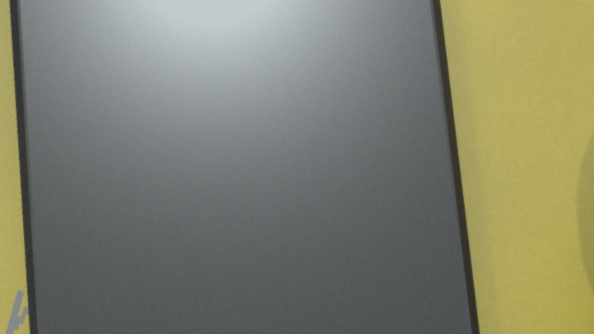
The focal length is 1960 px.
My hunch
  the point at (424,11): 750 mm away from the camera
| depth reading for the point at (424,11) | 335 mm |
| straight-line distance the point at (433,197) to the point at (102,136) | 56 mm |
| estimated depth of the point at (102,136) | 329 mm |
